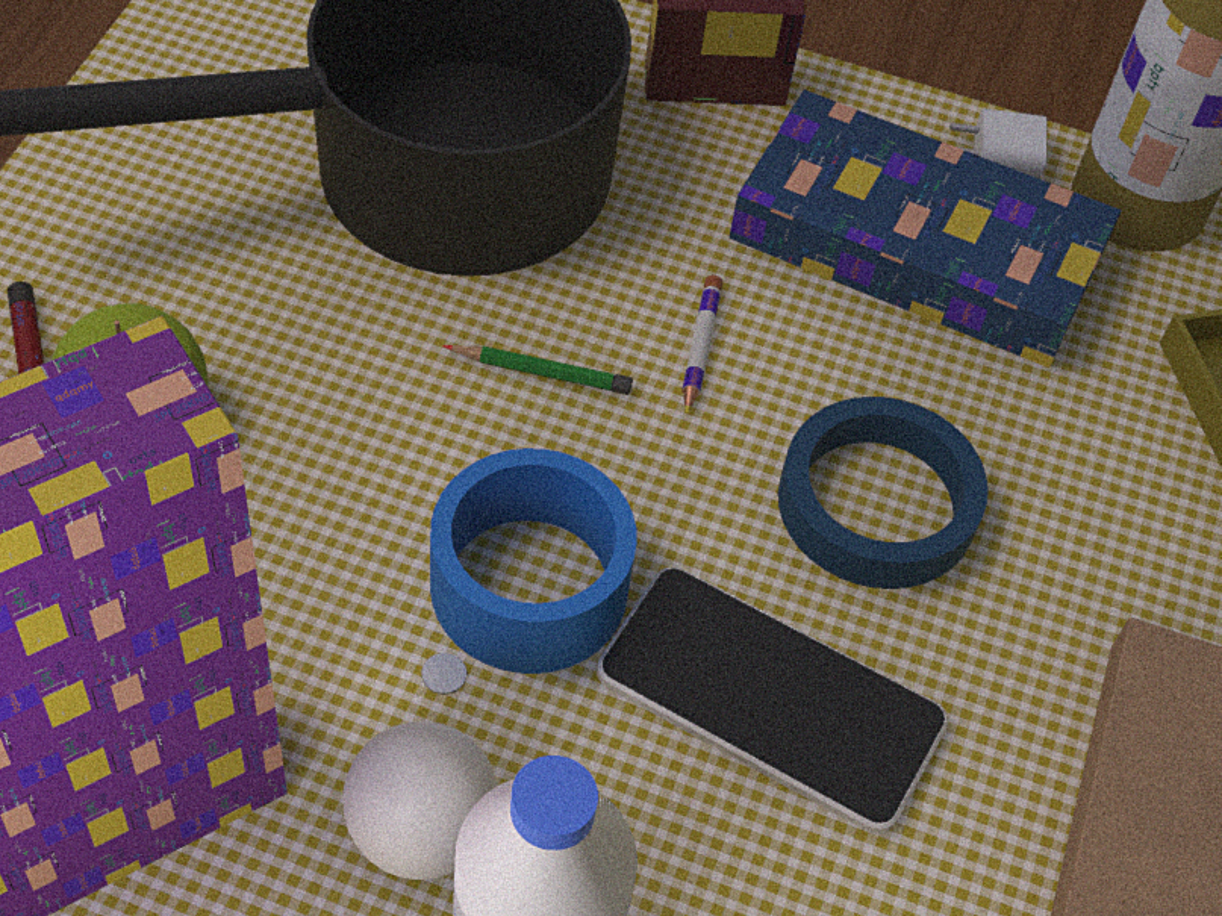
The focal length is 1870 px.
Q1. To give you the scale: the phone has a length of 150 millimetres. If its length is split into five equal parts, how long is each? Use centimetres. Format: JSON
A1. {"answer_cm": 3}

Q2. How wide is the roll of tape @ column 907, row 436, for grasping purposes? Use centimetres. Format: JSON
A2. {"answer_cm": 9.7}

